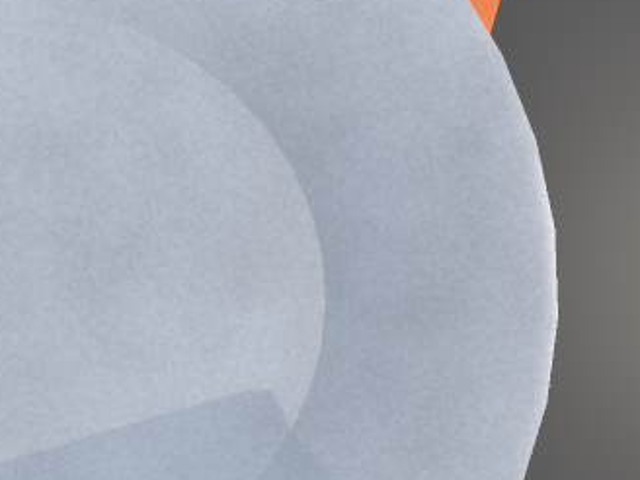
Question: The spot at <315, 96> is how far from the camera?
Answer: 12.4 centimeters

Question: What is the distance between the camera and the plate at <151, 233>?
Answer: 12.9 centimeters

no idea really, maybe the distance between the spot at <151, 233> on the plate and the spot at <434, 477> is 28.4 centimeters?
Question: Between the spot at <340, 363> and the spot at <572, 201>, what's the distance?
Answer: 4.6 centimeters

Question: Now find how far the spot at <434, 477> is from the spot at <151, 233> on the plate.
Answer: 5.4 centimeters

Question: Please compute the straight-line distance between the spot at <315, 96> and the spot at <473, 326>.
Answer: 4 centimeters

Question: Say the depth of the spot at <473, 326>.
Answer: 12.5 centimeters

